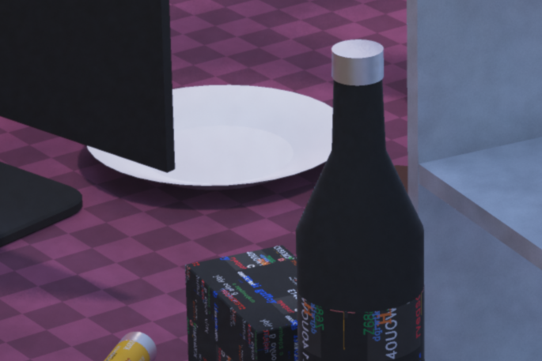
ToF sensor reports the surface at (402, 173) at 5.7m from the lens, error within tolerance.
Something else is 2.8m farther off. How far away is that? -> 8.5m
